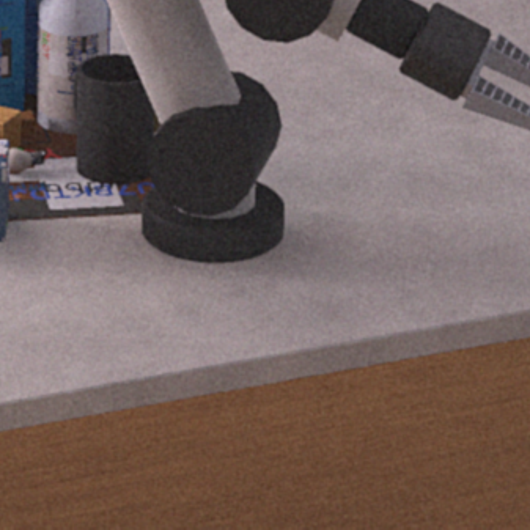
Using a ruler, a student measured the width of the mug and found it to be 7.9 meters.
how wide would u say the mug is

It looks closer to 0.07 meters, so I'd double-check that 7.9 meters.

